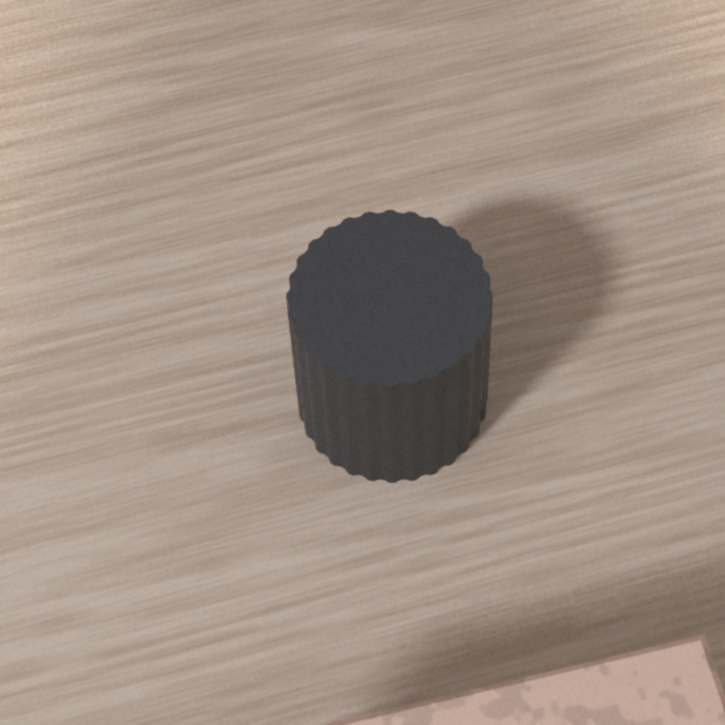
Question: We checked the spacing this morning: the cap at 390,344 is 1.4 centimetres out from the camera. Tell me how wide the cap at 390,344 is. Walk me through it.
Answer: 1.4 centimetres can't be right, so I'll go by the picture.
Distance ≈ 26.5 cm
Endpoints: (292, 356), (490, 336)
Span in pixels = √((490 − 292)² + (356 − 336)²) = 199 px
Focal length ≈ 2050 px
Physical span = distance × span in pixels ÷ focal length = 26.5 × 199 ÷ 2050 = 2.6 cm
